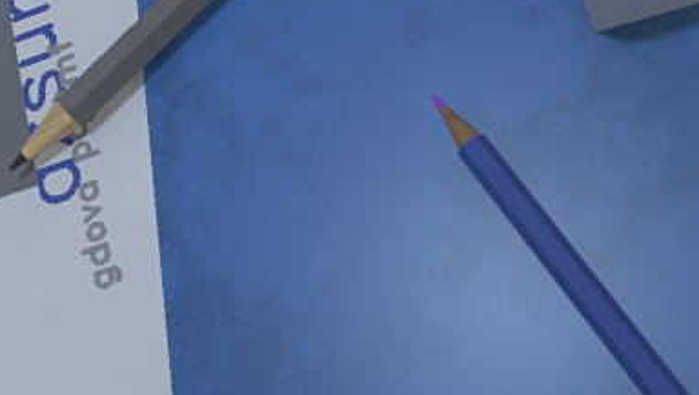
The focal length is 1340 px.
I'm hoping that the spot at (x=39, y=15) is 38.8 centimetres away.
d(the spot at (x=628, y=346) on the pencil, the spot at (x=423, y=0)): 9 centimetres
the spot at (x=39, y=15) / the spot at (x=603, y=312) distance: 15.7 centimetres
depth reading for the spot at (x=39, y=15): 33.2 centimetres
